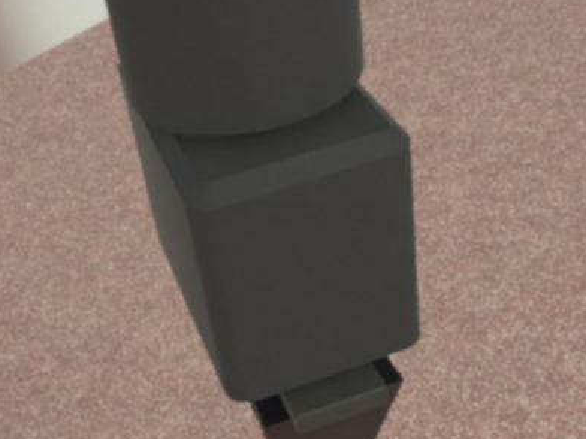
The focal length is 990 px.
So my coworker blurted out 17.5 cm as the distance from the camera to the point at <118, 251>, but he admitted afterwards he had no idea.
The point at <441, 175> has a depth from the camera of 243 cm.
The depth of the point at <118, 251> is 252.3 cm.
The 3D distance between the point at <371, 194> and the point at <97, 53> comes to 387.9 cm.
